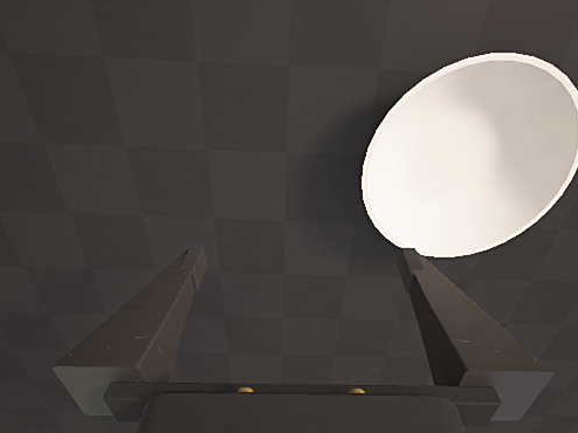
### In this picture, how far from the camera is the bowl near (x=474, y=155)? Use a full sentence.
Relative to the camera, the bowl near (x=474, y=155) sits at a depth of 8 inches.

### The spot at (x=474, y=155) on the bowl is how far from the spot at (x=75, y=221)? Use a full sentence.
The distance from the spot at (x=474, y=155) on the bowl to the spot at (x=75, y=221) is 11 inches.

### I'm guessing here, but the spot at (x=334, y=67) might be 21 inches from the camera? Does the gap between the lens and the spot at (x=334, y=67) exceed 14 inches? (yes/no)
no

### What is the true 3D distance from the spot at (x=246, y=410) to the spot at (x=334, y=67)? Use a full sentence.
A straight line from the spot at (x=246, y=410) to the spot at (x=334, y=67) would be 7 inches long.

